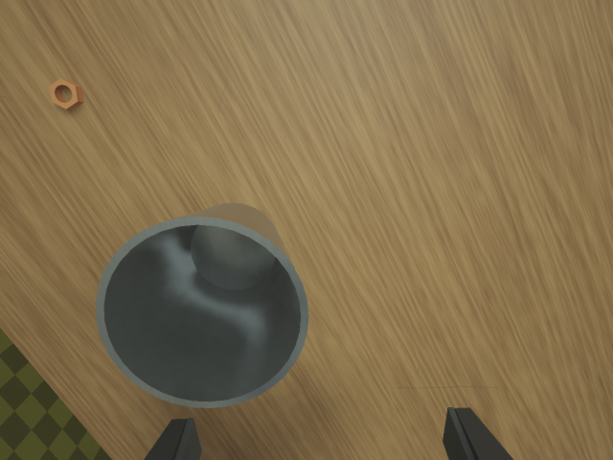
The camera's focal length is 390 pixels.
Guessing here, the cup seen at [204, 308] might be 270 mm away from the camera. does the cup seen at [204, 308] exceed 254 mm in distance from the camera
no
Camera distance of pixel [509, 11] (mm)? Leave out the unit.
202
